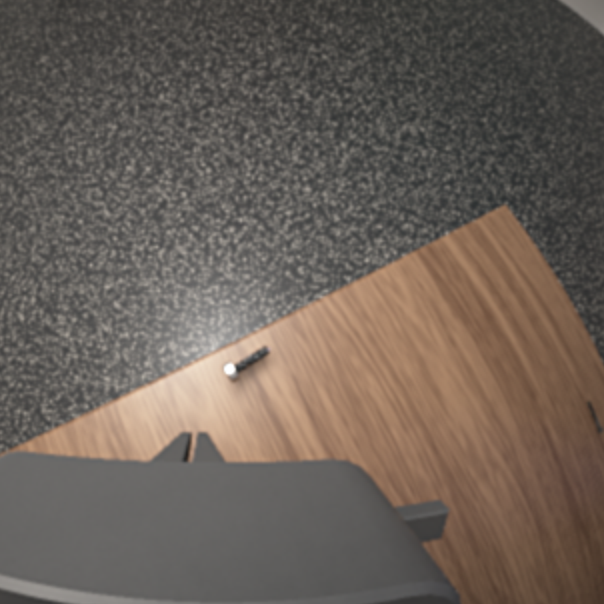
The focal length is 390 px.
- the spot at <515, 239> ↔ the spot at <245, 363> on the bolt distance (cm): 23.3
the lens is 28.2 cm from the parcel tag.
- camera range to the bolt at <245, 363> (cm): 21
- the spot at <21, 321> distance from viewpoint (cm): 82.7
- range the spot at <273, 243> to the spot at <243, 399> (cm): 80.3
